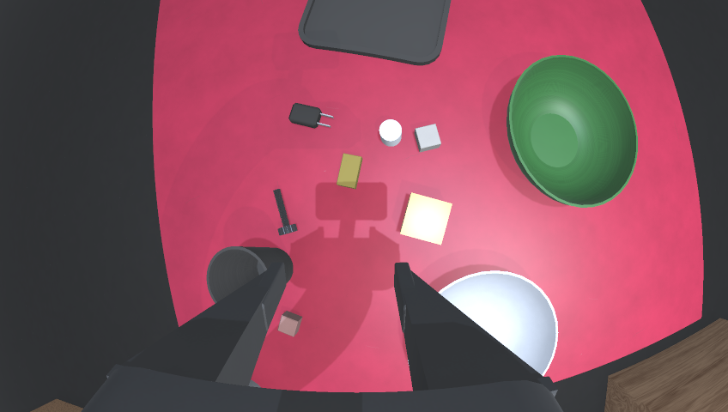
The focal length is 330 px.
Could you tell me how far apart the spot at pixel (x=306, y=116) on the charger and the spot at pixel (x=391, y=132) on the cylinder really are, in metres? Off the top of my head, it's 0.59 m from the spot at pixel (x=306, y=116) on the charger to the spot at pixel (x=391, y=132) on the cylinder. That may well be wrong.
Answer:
0.11 m
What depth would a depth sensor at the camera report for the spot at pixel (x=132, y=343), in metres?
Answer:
1.18 m
